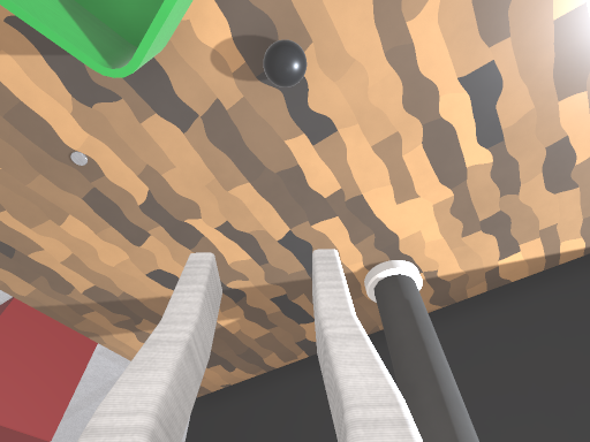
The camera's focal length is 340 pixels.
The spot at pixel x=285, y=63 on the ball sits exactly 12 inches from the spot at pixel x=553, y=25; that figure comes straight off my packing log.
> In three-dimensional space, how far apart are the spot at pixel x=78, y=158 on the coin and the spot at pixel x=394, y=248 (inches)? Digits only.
19.5
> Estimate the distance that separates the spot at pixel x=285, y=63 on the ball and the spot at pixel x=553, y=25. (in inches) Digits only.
12
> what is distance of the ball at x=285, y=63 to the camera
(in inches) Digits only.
13.8
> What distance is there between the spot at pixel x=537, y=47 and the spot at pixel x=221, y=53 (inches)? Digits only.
14.3
